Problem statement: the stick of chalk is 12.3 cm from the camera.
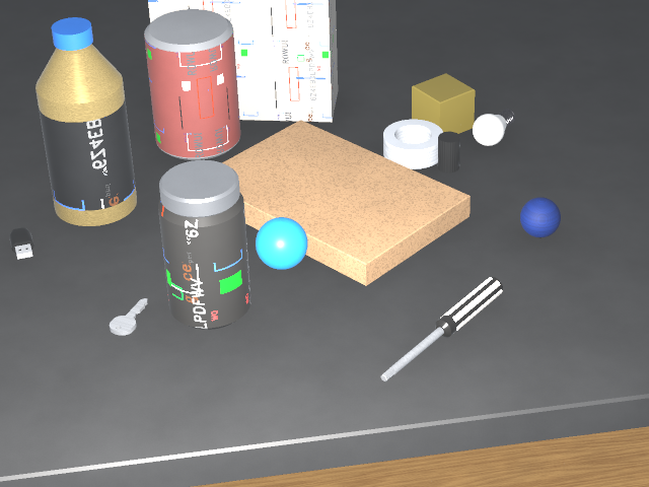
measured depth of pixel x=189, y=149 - 125.6 cm
